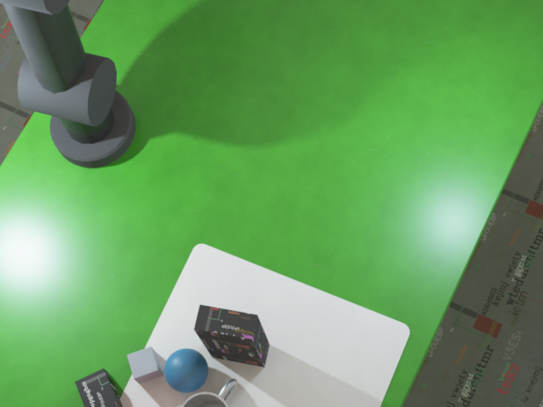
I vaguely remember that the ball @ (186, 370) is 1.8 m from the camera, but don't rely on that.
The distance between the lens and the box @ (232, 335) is 1.5 m.
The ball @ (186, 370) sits 1.6 m from the camera.
